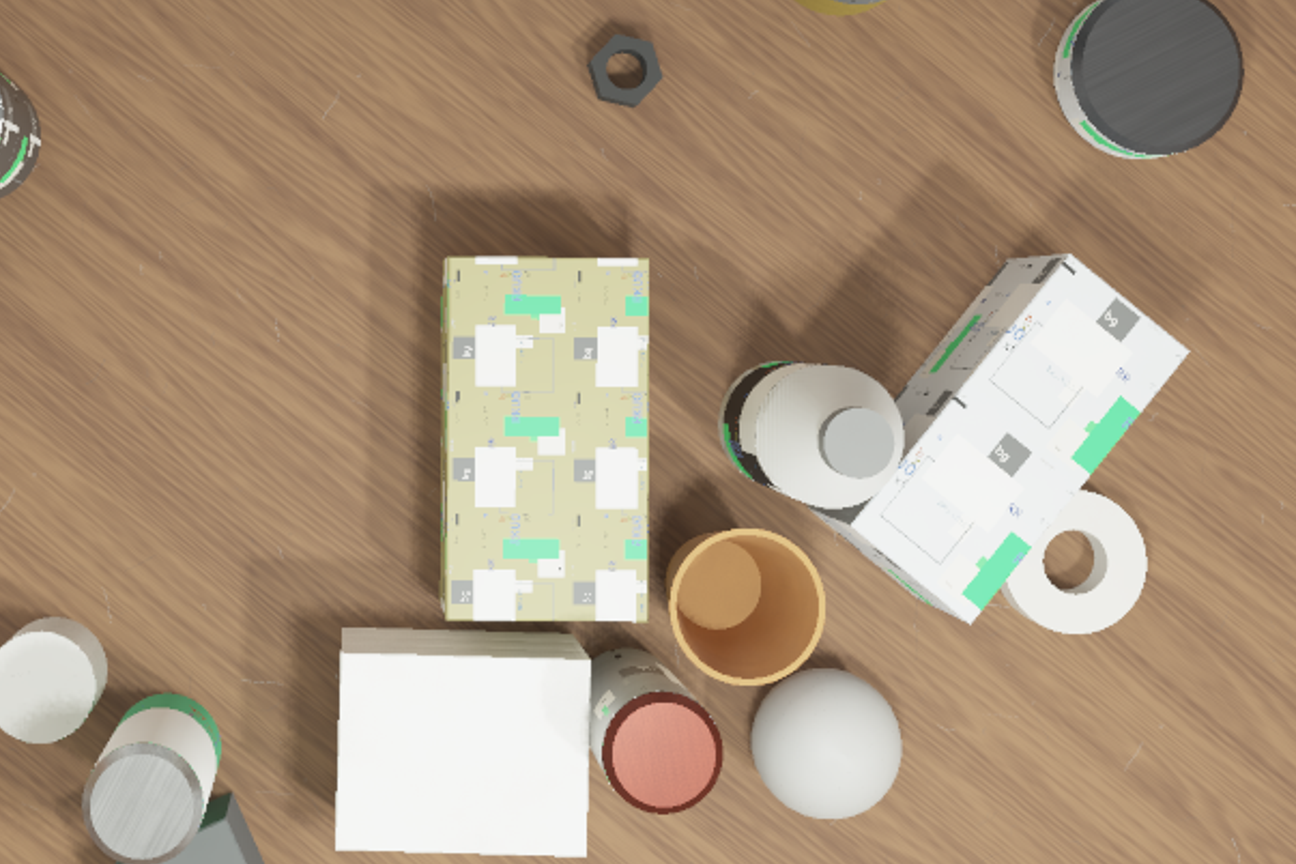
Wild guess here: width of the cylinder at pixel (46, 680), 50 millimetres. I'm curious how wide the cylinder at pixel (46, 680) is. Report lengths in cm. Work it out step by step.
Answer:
Distance: about 102.1 cm
Edges: (3, 647), (89, 712)
Apparent size = sqrt((89 - 3)^2 + (712 - 647)^2) = 108 px
Focal length: about 2160 px
Actual size = distance * apparent size / focal length = 102.1 * 108 / 2160 = 5.1 cm
